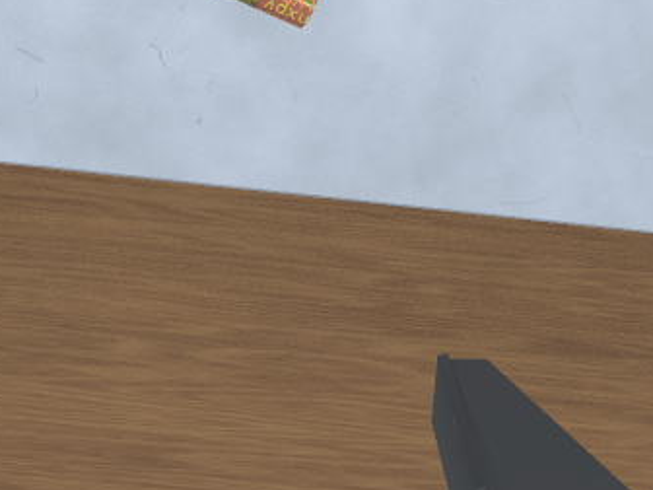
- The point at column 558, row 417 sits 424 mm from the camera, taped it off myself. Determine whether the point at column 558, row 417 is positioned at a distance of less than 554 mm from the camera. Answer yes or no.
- yes
